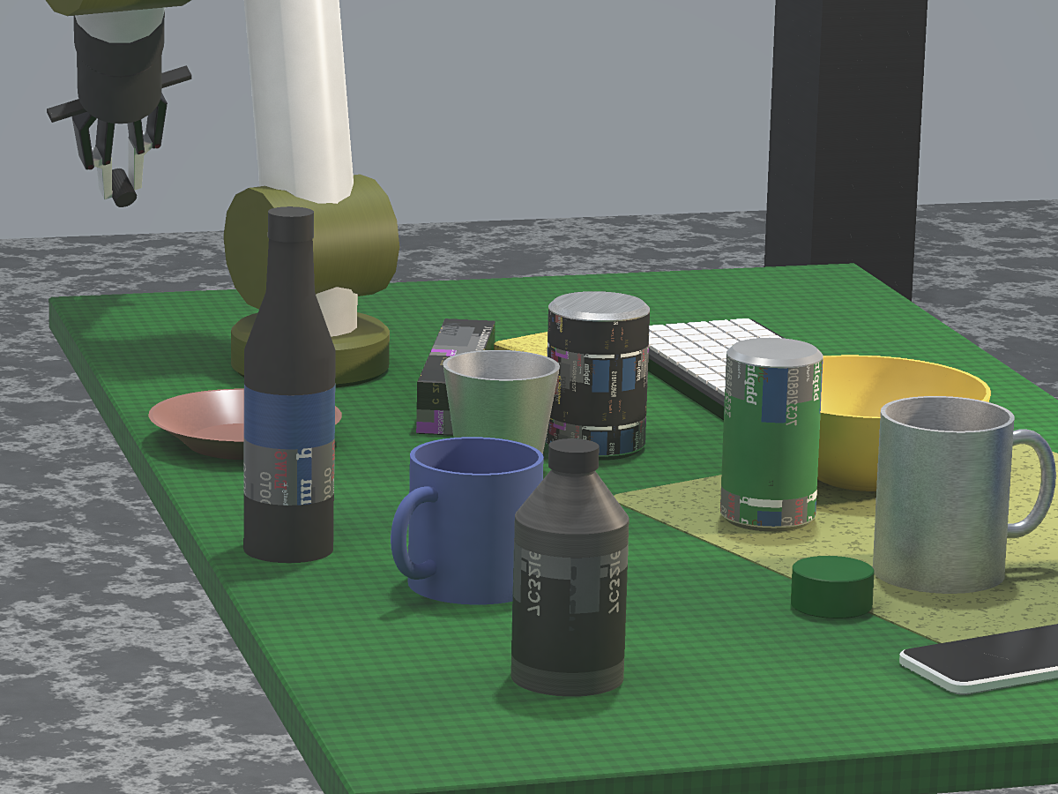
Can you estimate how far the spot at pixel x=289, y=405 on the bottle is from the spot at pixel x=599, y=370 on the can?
Going straight from the spot at pixel x=599, y=370 on the can to the spot at pixel x=289, y=405 on the bottle covers 1.1 feet.

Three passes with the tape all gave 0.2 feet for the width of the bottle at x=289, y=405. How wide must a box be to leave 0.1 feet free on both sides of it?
That would be 0.4 feet.

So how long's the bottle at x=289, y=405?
The span of the bottle at x=289, y=405 along its longest direction is 0.8 feet.

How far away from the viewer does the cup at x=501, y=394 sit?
The distance from the camera to the cup at x=501, y=394 is 8.9 feet.

